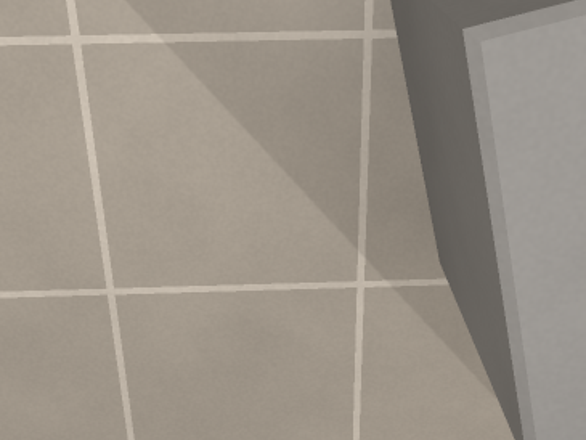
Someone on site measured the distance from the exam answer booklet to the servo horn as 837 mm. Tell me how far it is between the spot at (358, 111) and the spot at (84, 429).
91 mm

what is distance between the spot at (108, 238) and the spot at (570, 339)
89 mm

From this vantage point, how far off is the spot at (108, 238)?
145 mm

